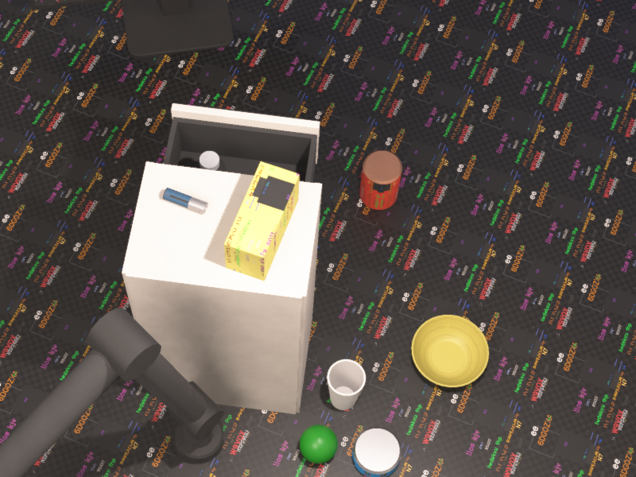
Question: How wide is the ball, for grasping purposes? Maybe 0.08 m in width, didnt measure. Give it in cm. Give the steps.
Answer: Distance ≈ 210.8 cm
Edges: (300, 444), (337, 444)
Size in the image = 337 − 300 = 37 px
Focal length ≈ 1220 px
True size = distance × size in the image / focal length = 210.8 × 37 / 1220 = 6.4 cm
